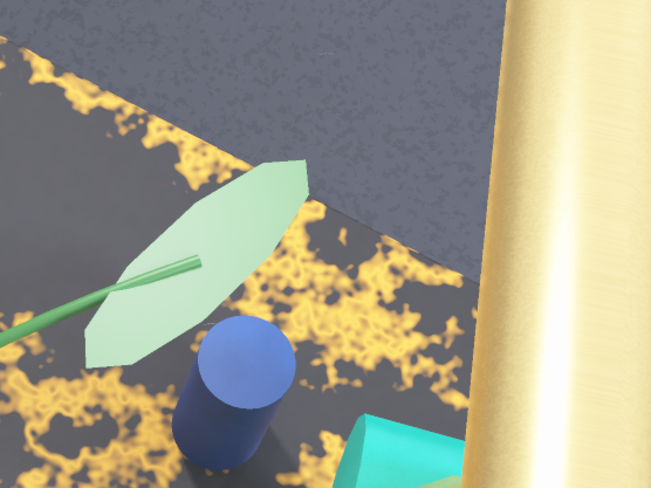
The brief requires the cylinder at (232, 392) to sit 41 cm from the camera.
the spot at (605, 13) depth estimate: 78.5 cm.
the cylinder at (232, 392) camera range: 100.9 cm.
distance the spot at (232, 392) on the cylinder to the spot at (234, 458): 7.4 cm.
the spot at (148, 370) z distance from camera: 110 cm.
